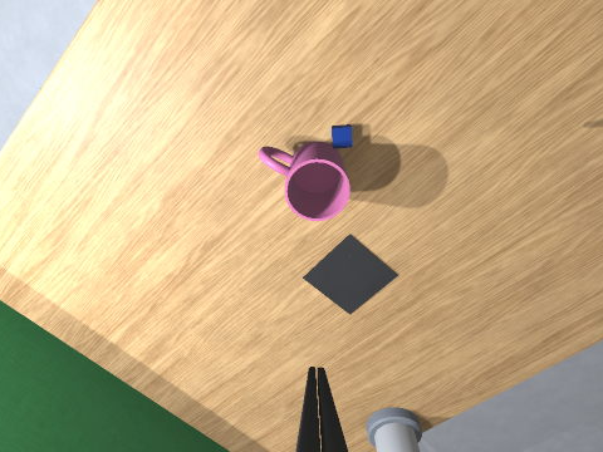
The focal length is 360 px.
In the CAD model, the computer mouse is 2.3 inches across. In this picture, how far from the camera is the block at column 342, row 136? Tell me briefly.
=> 15.6 inches, roughly.
